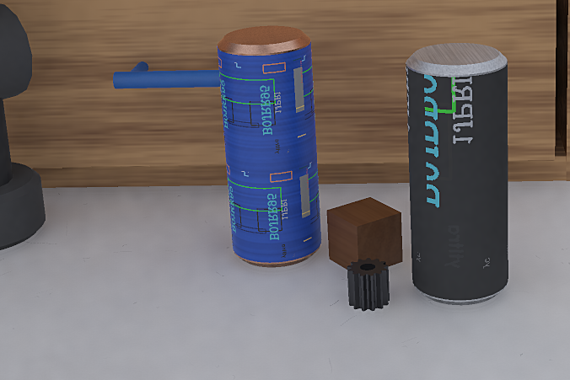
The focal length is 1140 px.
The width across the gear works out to 21mm.
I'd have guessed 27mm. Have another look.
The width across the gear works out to 21mm.
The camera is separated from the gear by 608mm.
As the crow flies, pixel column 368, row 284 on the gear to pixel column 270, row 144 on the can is 97mm.
